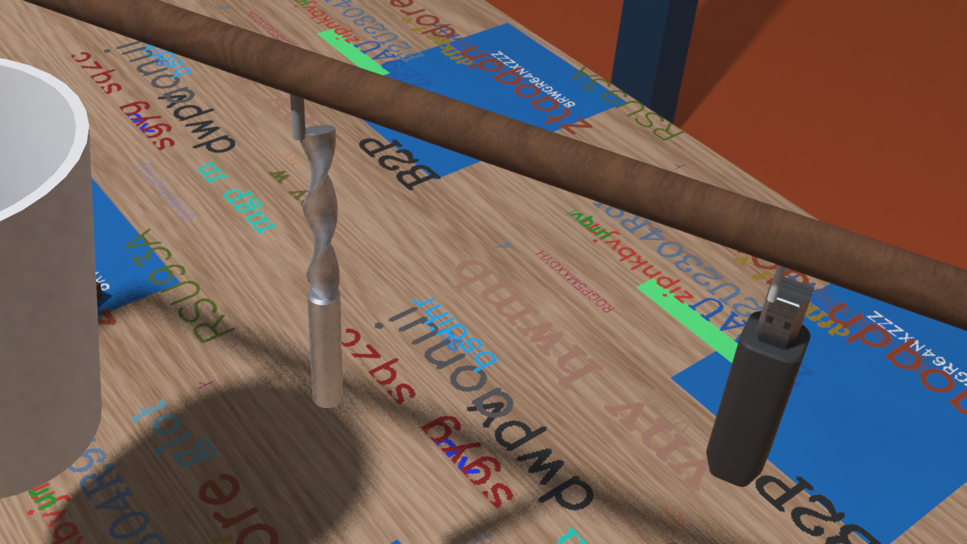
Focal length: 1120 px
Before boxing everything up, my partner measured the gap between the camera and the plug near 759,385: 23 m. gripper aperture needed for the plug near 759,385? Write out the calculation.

23 m can't be right, so I'll go by the picture.
Distance from the camera: about 22.9 cm
Edge pixels: (730, 370), (790, 391)
Span in the image = sqrt((790 - 730)^2 + (391 - 370)^2) = 64 px
Physical span = distance from the camera * span in the image / focal length = 22.9 * 64 / 1120 = 1.3 cm
